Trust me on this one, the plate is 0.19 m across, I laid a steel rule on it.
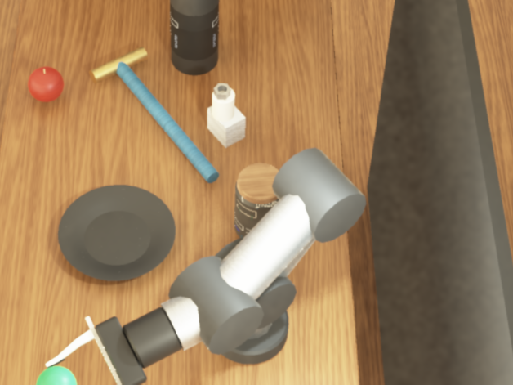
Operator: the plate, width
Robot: 0.19 m wide.
